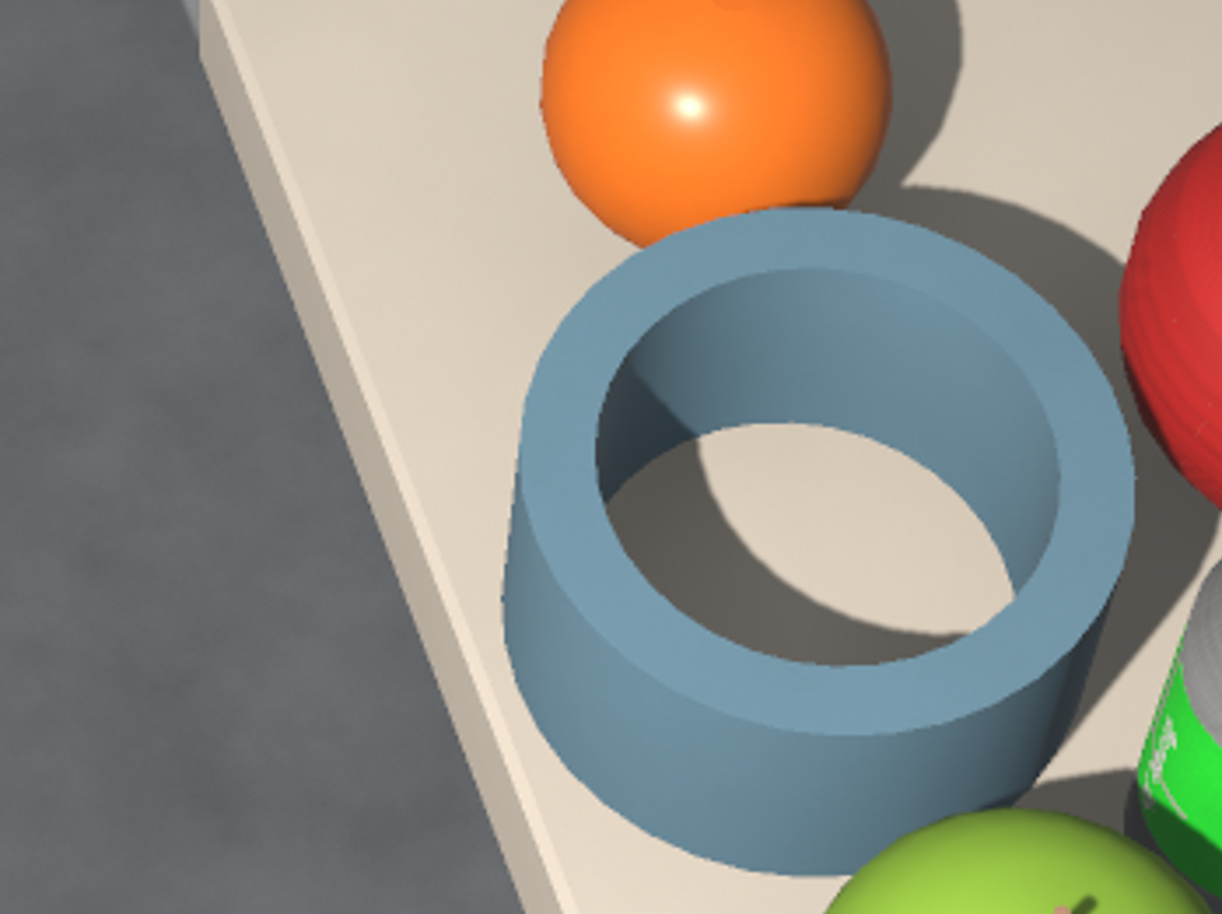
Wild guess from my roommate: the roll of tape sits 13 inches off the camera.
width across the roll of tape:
4 inches
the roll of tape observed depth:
32 inches
